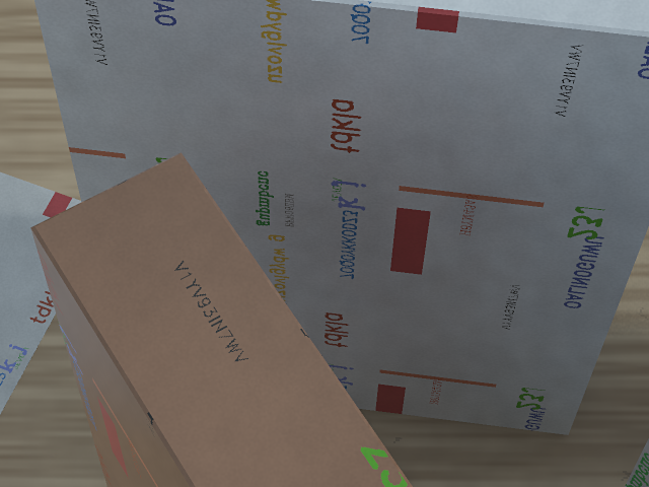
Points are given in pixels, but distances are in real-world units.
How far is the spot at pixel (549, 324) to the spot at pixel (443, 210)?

~0.066 metres

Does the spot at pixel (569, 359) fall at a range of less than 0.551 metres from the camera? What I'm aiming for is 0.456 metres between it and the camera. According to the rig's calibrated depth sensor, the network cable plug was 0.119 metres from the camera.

yes

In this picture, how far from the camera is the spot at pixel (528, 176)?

~0.38 metres

